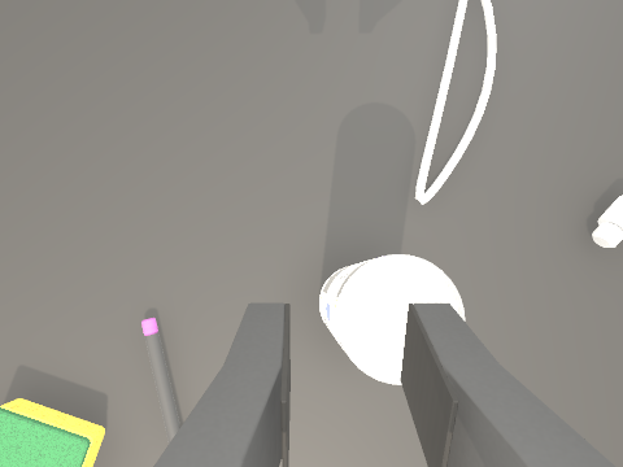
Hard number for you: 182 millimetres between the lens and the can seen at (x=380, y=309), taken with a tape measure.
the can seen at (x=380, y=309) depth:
182 millimetres.
